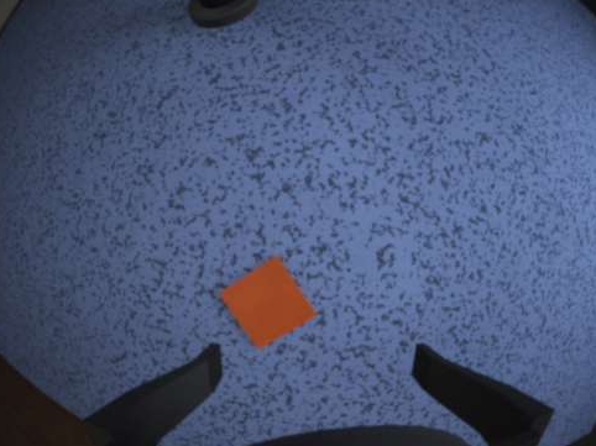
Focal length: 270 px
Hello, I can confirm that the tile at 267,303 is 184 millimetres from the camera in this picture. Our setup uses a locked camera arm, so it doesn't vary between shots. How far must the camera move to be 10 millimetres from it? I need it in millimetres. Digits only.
174
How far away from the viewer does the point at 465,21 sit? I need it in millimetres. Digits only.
194
